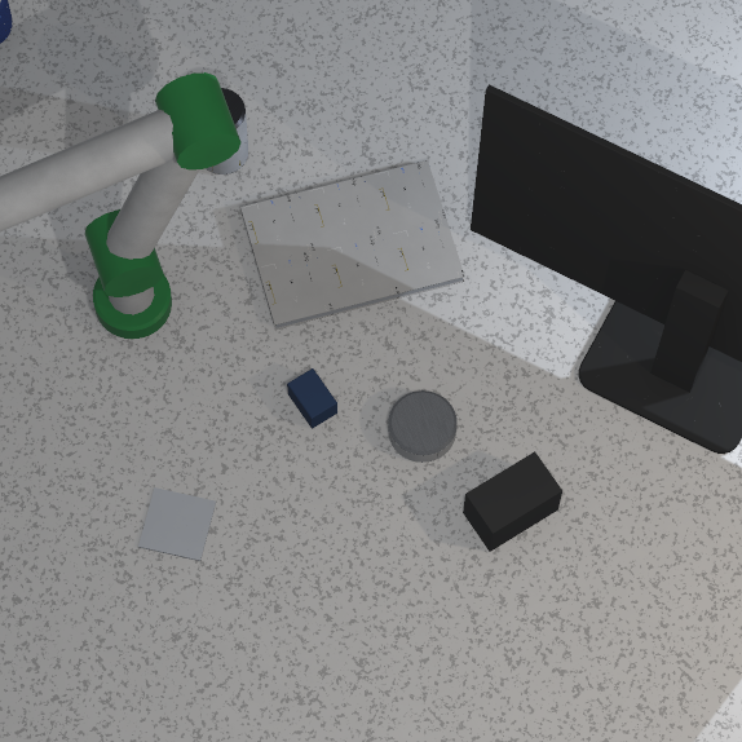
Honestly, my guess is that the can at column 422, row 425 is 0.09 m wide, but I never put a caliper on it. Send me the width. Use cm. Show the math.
Distance ≈ 323.0 cm
Edge pixels: (388, 426), (456, 426)
Apparent span = 456 − 388 = 68 px
Focal length ≈ 2620 px
Physical span = distance × apparent span / focal length = 323.0 × 68 / 2620 = 8.4 cm
